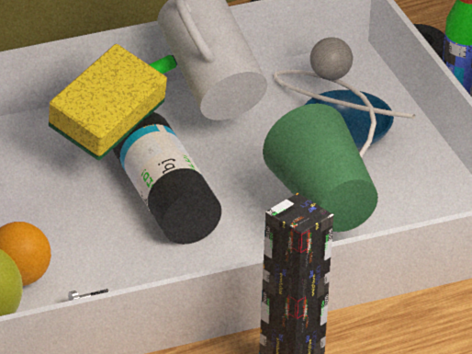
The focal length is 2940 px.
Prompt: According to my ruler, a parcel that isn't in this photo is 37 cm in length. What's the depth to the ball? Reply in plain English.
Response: Maybe 290 cm.

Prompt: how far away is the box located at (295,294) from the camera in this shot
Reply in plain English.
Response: It's roughly 254 cm from the lens.

